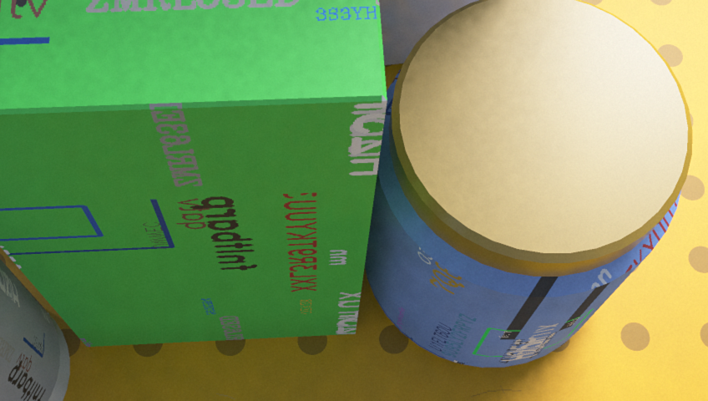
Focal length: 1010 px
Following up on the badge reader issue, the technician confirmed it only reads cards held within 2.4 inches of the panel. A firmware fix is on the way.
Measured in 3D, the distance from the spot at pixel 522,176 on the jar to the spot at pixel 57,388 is 6.9 inches.
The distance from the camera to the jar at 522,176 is 10.4 inches.
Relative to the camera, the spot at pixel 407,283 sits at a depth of 12.1 inches.
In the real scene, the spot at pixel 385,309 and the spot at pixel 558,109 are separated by 4.4 inches, point to point.
